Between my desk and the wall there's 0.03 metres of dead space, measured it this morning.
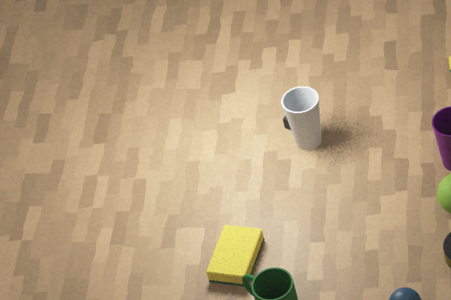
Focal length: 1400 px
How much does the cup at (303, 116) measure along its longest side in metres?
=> 0.12 metres
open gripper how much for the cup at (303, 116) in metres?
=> 0.06 metres
